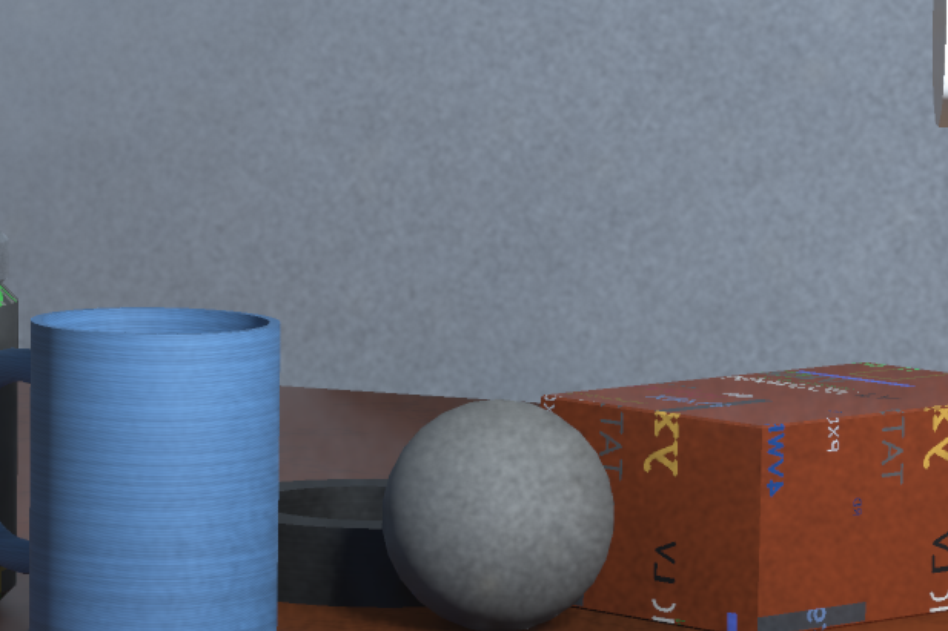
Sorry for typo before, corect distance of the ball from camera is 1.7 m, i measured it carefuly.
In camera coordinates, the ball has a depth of 1.7 m.
